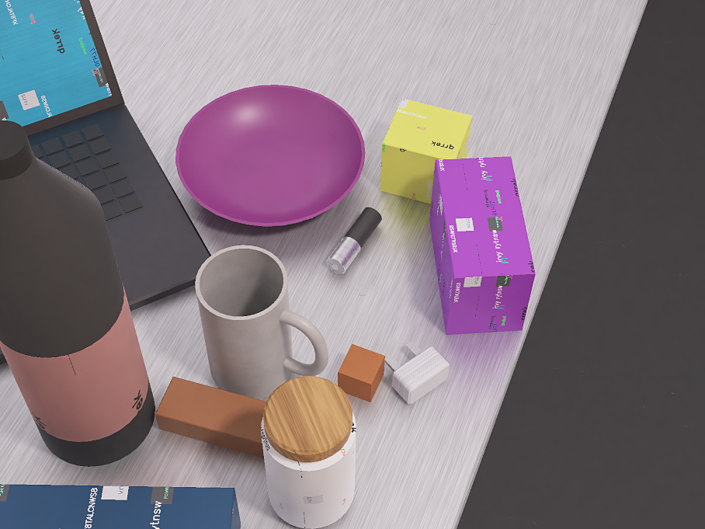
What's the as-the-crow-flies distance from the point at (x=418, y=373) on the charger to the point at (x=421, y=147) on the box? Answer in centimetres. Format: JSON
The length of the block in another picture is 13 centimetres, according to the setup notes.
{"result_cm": 20.3}
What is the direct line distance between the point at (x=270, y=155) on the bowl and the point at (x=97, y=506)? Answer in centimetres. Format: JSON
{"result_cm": 38.5}
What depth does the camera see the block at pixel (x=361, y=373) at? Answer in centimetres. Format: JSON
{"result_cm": 86.4}
